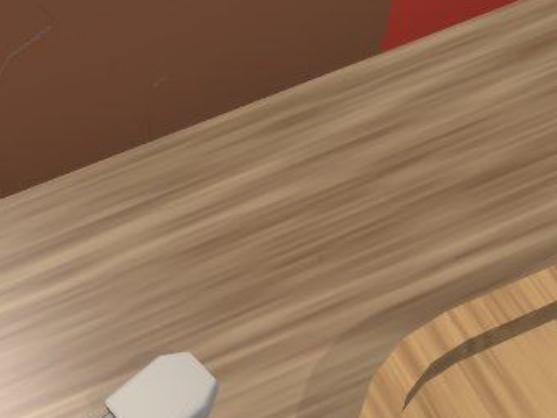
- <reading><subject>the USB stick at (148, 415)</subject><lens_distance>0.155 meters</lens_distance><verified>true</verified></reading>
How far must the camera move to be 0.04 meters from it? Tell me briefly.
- That would be 0.115 meters.
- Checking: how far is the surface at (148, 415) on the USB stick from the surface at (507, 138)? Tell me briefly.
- It comes to 0.113 meters.
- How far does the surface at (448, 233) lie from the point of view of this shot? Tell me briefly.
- The depth is 0.189 meters.
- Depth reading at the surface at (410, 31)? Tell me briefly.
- 0.222 meters.
